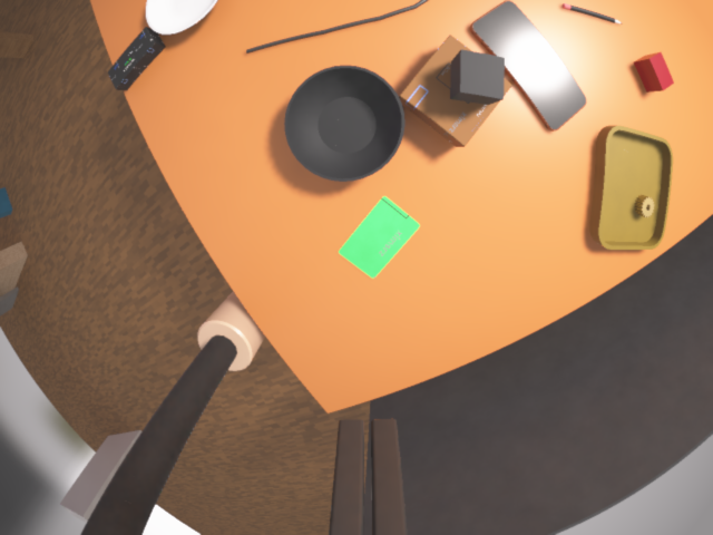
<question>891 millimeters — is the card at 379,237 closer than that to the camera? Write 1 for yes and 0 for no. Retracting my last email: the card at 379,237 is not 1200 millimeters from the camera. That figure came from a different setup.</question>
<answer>1</answer>
